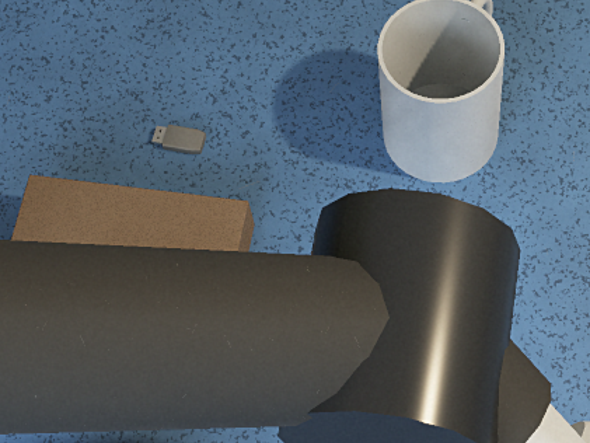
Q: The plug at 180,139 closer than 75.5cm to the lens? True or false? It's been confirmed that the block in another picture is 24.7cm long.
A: False
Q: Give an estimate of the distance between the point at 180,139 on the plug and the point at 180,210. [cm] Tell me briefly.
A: Just about 8.4cm.
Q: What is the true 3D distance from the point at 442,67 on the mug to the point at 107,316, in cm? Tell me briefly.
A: Roughly 54.4cm in a straight line.
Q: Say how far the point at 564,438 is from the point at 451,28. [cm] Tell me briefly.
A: About 40.8cm.
